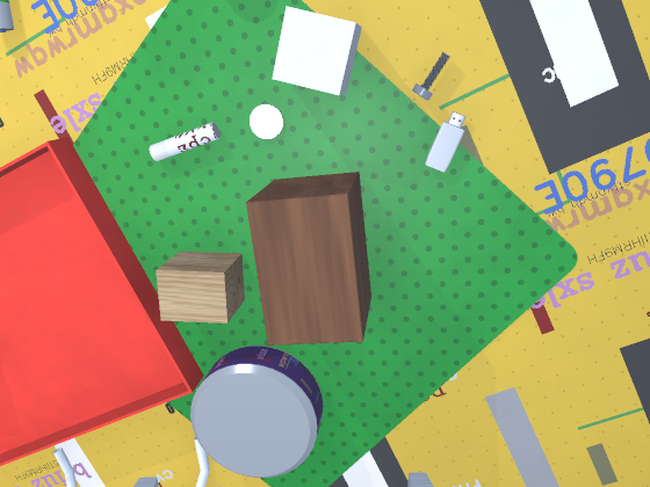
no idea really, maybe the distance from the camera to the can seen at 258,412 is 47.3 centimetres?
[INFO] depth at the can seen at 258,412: 37.9 centimetres
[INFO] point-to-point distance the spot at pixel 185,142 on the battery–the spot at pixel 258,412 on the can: 17.6 centimetres
